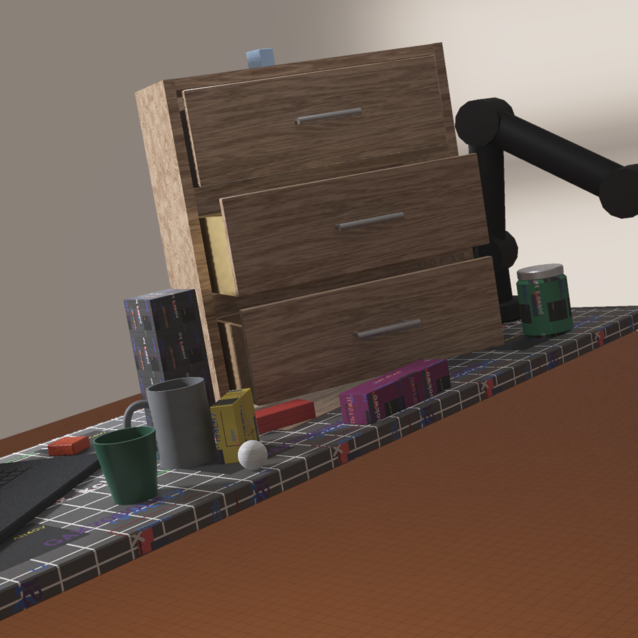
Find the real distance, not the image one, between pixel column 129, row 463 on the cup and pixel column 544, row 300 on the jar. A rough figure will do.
Just about 0.8 m.

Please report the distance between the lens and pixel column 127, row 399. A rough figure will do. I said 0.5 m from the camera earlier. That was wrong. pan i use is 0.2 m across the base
Looks like 6.9 m.

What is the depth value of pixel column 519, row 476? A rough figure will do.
Looks like 4.2 m.

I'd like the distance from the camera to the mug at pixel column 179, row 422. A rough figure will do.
1.4 m from the camera.

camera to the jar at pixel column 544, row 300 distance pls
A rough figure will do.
That's 1.9 m.

